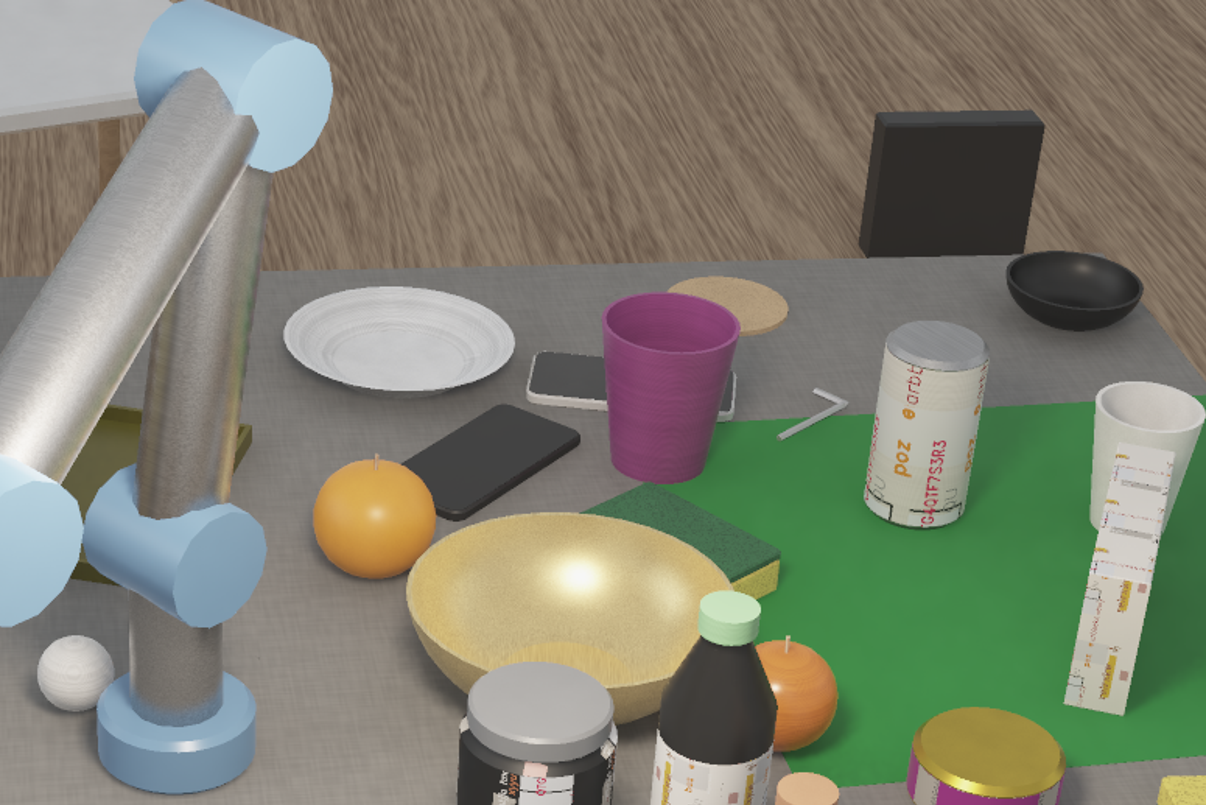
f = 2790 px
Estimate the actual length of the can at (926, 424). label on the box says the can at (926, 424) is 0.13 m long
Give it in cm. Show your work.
Real size ≈ 13.0 cm (your figure)
So the length is 13.0 cm.
